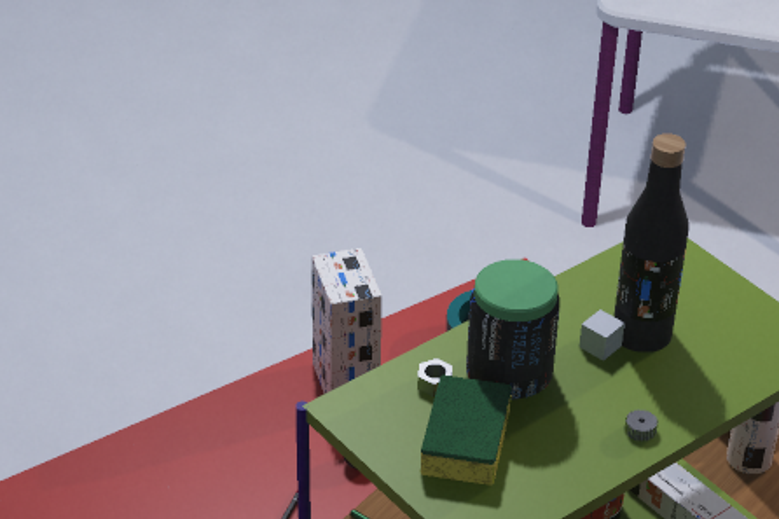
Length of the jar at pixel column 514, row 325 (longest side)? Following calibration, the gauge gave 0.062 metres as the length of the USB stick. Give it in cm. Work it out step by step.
Distance from the camera ≈ 182.2 cm
Edge pixels: (509, 383), (517, 259)
Apparent size = √((517 - 509)² + (383 - 259)²) = 124 px
Focal length ≈ 1920 px
True size = distance from the camera · apparent size / focal length = 182.2 · 124 / 1920 = 11.8 cm
